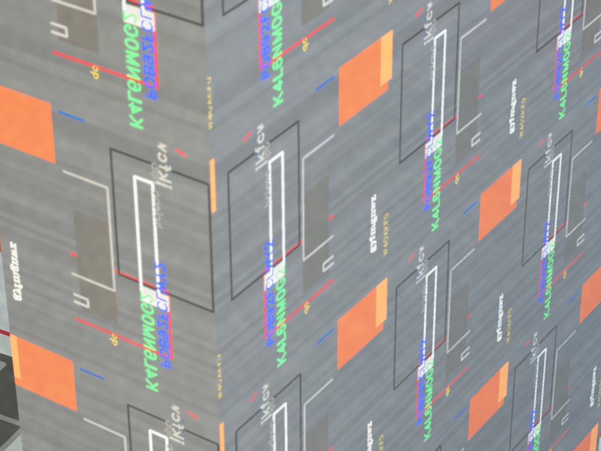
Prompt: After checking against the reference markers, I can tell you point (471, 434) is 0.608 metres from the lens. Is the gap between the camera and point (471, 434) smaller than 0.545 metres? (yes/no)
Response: No

